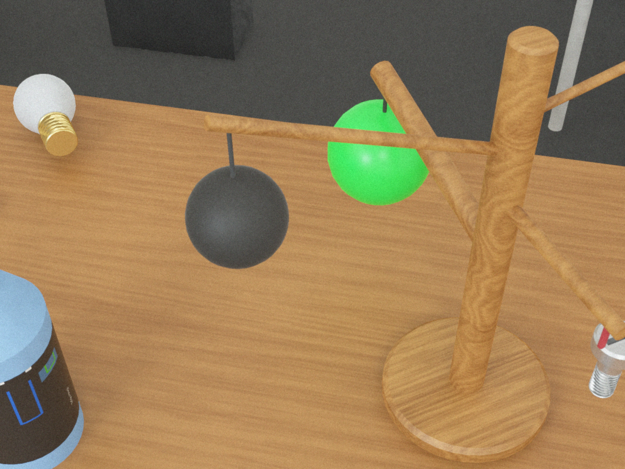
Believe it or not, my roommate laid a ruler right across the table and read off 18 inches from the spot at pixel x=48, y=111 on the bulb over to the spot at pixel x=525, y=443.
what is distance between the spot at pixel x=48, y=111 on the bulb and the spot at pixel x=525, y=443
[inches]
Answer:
18
